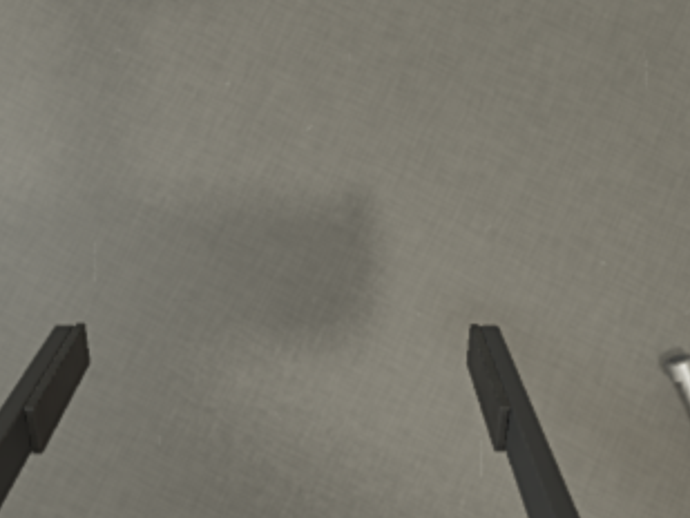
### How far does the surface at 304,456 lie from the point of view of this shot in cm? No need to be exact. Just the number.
29

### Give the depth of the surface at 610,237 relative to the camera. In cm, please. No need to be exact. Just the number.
29

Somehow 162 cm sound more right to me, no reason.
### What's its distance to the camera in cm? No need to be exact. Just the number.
29

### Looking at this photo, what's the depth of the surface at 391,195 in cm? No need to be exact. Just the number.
29

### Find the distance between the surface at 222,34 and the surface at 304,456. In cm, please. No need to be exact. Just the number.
19

